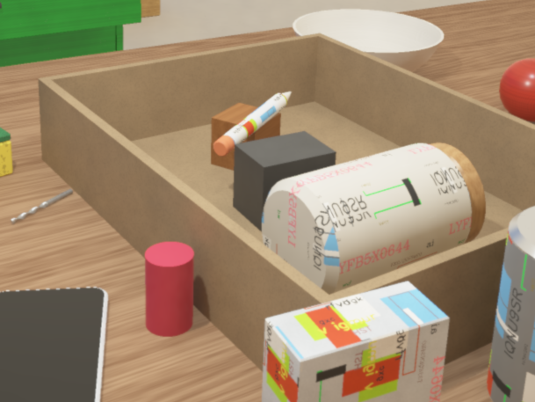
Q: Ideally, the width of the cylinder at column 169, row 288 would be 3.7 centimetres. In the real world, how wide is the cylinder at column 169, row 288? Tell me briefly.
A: Just about 2.9 centimetres.
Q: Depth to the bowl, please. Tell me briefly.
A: Depth: 111.8 centimetres.
